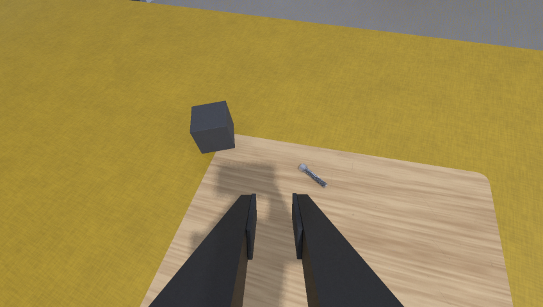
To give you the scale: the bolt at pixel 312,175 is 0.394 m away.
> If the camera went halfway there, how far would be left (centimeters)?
19.7
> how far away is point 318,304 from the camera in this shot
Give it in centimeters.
9.7
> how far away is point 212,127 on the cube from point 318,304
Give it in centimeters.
34.3
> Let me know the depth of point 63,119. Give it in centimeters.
55.2
